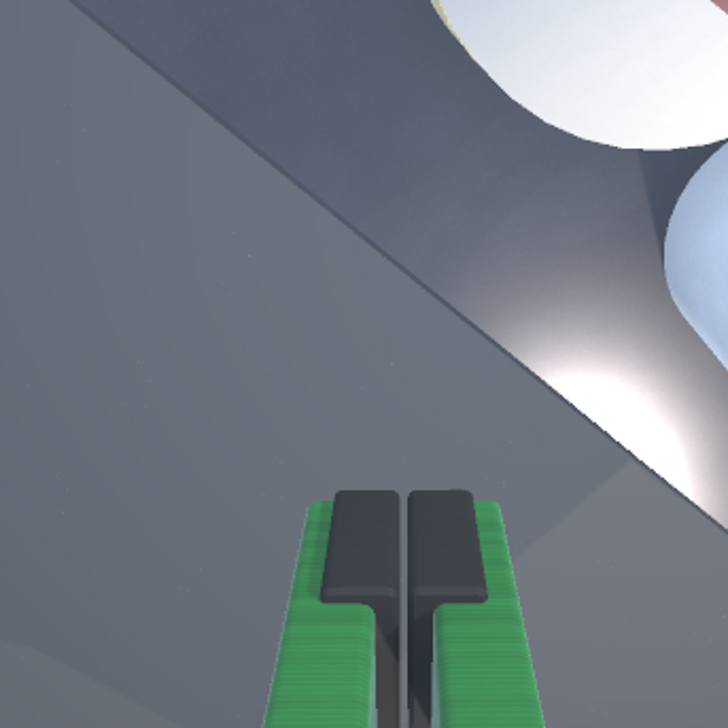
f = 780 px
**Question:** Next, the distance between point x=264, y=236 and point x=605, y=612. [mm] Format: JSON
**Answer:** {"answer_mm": 830}

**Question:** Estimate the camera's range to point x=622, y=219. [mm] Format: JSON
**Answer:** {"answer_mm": 212}

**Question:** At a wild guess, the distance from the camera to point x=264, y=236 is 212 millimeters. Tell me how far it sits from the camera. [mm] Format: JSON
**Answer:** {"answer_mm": 1034}

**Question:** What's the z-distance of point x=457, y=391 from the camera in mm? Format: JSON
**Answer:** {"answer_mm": 1115}

